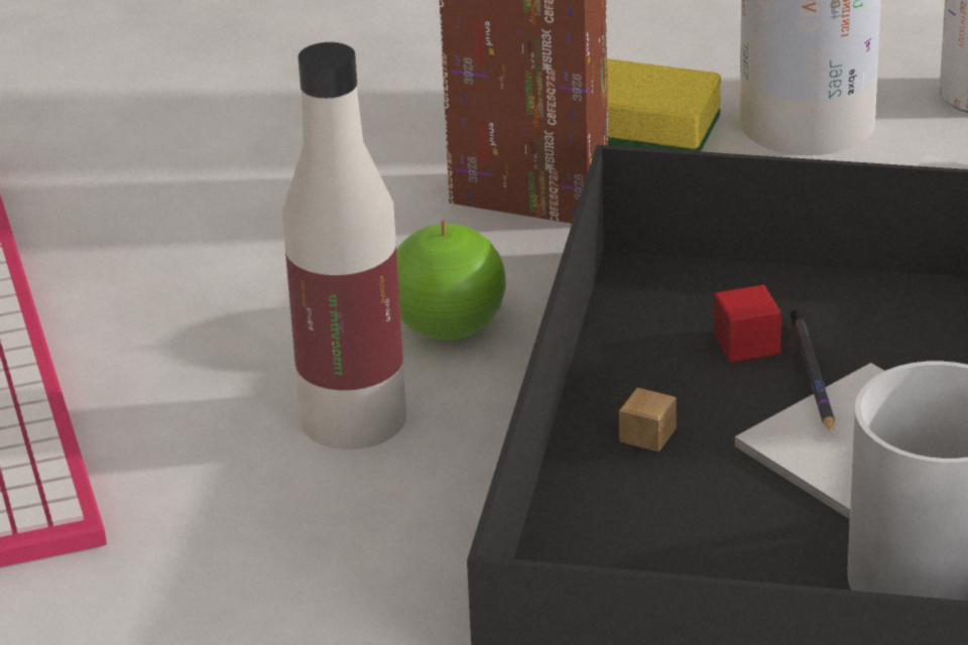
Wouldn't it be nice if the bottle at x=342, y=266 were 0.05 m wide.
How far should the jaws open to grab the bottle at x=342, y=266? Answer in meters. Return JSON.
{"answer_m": 0.06}
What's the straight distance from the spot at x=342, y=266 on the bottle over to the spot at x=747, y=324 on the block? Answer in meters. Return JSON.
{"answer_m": 0.25}
